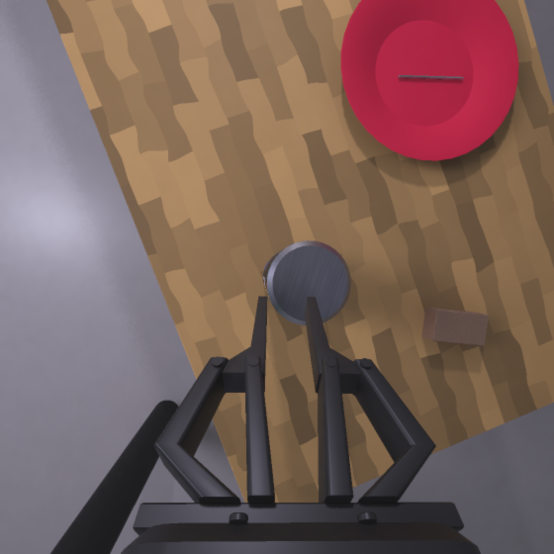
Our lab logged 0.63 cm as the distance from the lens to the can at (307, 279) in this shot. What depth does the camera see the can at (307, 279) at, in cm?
That 0.63 cm doesn't fit this picture. I'd estimate 20.4 cm.
